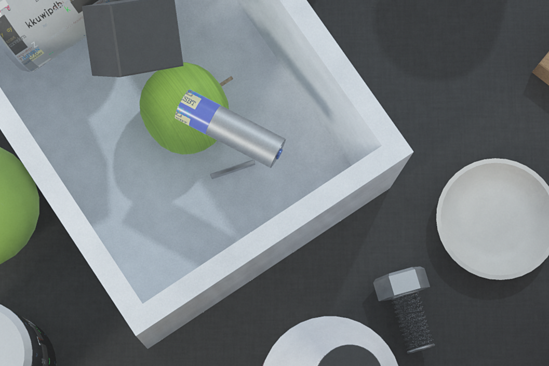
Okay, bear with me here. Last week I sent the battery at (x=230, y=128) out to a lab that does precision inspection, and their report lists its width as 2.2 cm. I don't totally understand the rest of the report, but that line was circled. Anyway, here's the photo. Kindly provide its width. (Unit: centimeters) 2.2
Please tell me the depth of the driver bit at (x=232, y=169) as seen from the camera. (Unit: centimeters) 100.3
